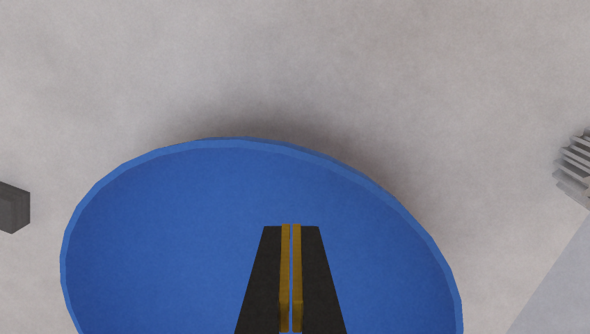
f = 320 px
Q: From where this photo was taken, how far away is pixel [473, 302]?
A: 19.9 cm
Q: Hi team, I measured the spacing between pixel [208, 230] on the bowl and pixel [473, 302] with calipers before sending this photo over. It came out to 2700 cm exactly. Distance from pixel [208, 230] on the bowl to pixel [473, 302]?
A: That 2700 cm doesn't fit this picture. I'd estimate 17.3 cm.
